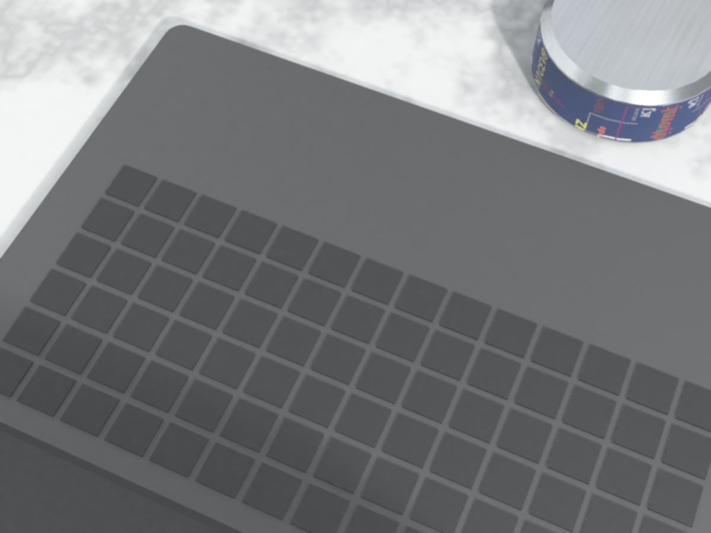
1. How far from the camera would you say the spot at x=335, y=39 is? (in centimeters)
49.2 cm
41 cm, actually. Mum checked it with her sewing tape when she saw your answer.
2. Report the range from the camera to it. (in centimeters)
41 cm
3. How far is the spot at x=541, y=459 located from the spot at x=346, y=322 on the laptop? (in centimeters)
7.6 cm
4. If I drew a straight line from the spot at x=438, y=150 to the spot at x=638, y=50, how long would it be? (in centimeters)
8.1 cm
